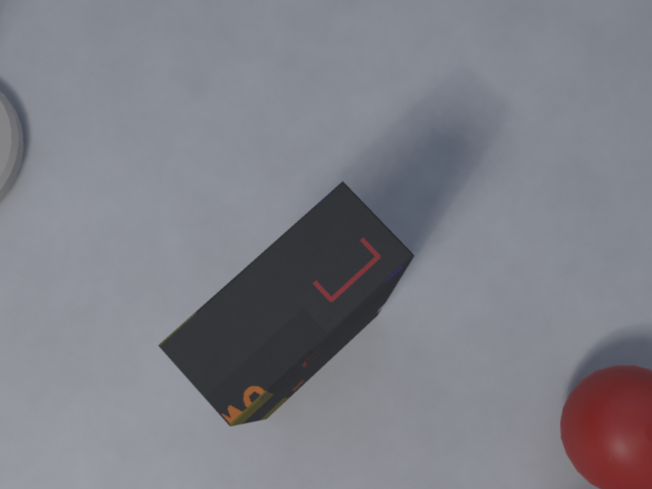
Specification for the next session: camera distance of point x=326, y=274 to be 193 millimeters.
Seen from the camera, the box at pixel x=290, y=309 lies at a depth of 268 millimeters.
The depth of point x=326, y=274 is 271 millimeters.
